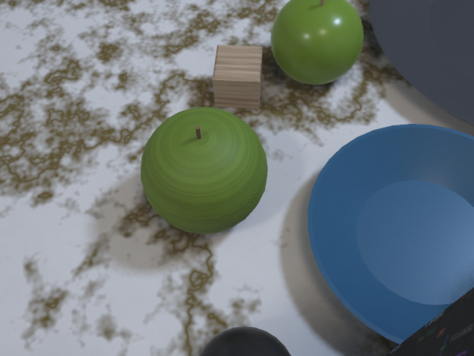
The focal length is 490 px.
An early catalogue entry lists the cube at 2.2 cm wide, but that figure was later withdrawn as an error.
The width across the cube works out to 3.5 cm.
